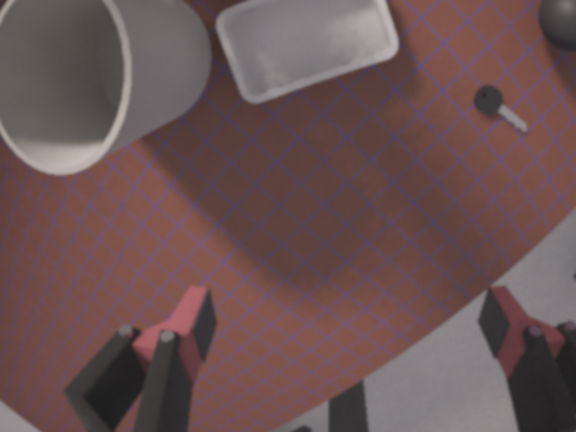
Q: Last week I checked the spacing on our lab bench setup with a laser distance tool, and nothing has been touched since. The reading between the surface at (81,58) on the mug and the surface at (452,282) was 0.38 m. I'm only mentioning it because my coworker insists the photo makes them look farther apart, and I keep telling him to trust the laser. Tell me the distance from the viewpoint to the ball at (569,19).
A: 0.177 m
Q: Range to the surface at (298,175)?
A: 0.297 m
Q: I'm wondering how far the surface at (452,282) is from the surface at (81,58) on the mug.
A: 0.38 m
